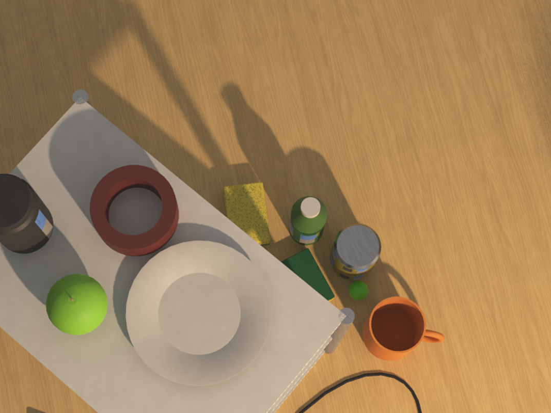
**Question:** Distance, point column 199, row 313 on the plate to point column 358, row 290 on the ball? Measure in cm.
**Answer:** 42

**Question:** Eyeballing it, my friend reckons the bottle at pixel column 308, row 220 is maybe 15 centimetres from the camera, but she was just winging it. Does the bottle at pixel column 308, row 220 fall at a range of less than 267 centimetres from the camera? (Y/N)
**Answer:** Y

